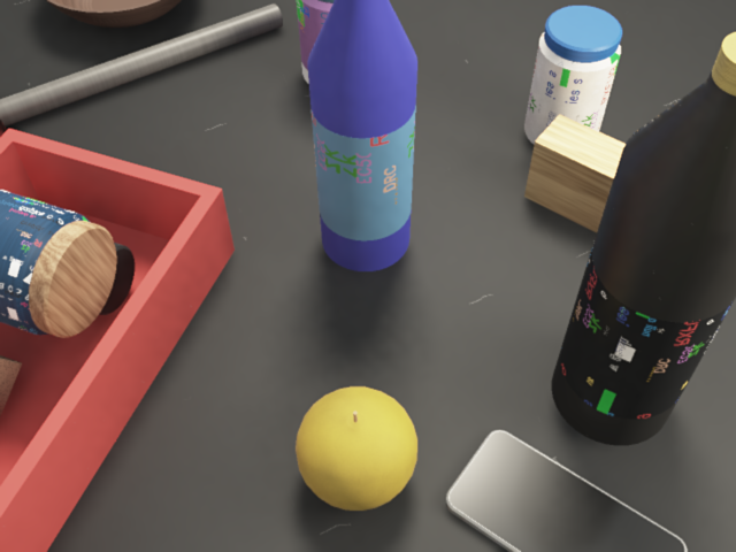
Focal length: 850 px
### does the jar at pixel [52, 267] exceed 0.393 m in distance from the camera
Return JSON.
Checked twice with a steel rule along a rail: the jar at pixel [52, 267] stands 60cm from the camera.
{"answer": true}

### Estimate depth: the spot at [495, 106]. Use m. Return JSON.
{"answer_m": 0.916}

